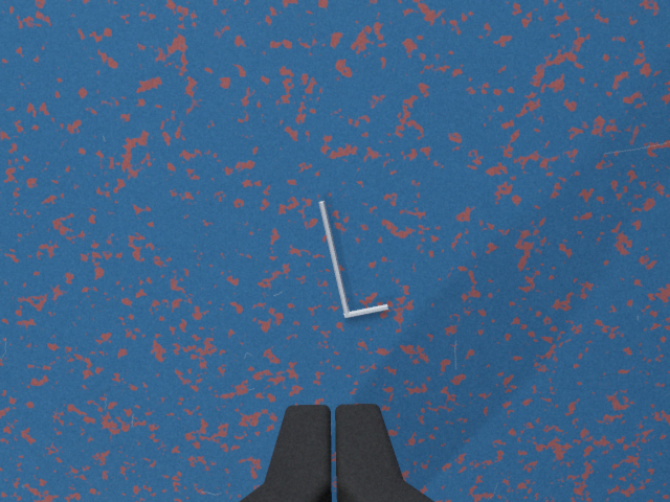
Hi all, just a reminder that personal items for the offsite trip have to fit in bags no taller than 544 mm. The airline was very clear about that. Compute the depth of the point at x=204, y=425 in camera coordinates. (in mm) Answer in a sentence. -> That's 312 mm.
